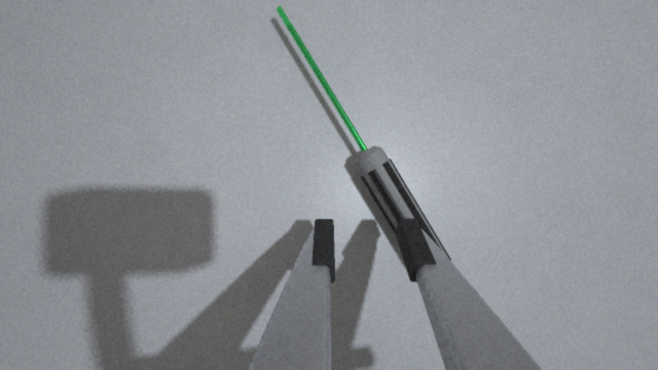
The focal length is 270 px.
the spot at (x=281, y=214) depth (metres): 0.14
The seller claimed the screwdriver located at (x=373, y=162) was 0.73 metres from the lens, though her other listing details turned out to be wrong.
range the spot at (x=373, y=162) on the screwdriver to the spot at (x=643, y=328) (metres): 0.205
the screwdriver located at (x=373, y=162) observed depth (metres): 0.133
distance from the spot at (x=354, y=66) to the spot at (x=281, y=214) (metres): 0.09
